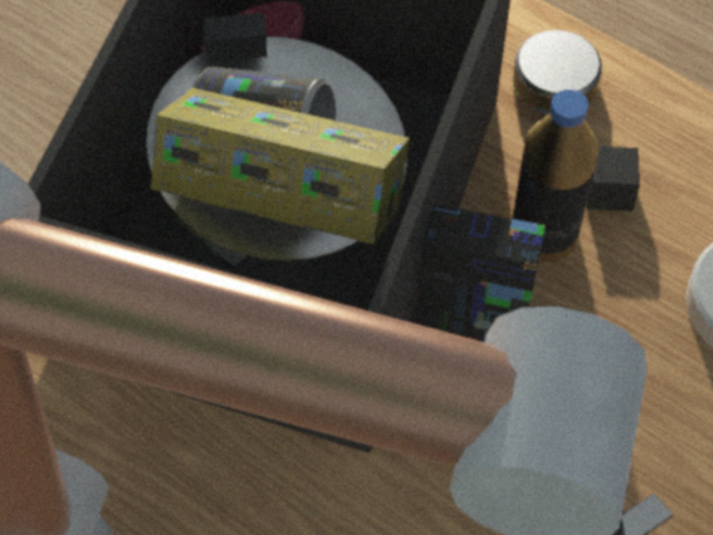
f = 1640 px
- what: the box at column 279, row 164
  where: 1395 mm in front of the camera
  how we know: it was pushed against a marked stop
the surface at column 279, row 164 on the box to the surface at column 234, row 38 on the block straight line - 219 mm.
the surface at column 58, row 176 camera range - 1437 mm.
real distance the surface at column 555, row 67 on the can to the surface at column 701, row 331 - 330 mm.
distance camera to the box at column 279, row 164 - 1395 mm.
